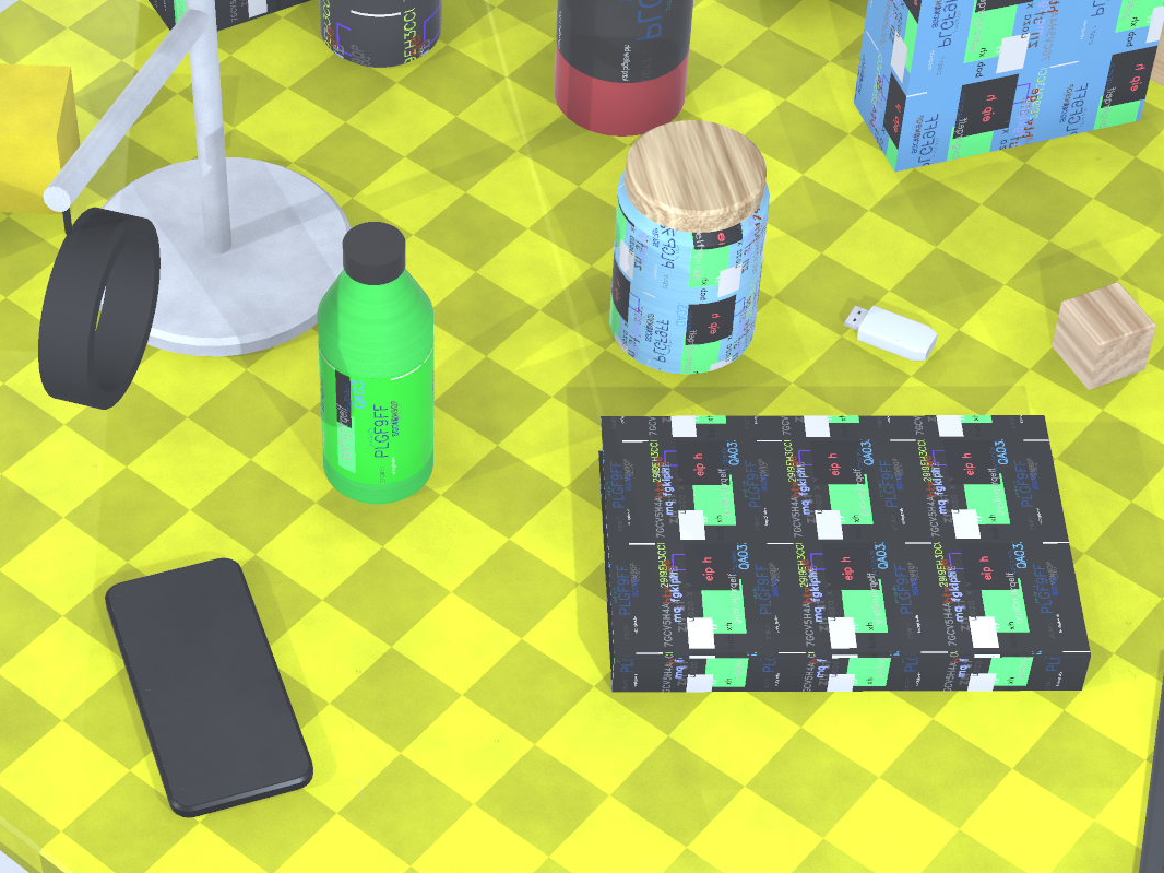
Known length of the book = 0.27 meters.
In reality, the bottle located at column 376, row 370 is 0.07 meters wide.
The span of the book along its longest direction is 0.27 meters.
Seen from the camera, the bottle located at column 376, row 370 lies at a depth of 1.68 meters.
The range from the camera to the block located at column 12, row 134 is 1.88 meters.
